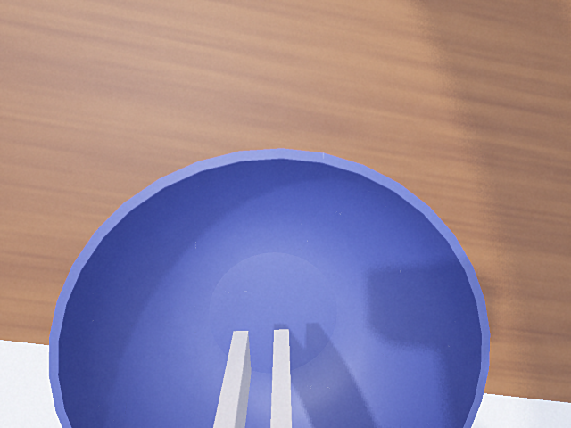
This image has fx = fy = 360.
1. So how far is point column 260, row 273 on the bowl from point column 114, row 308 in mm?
61 mm
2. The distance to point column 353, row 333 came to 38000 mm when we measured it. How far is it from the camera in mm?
That 38000 mm doesn't fit this picture. I'd estimate 169 mm.
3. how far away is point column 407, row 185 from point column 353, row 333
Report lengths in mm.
74 mm
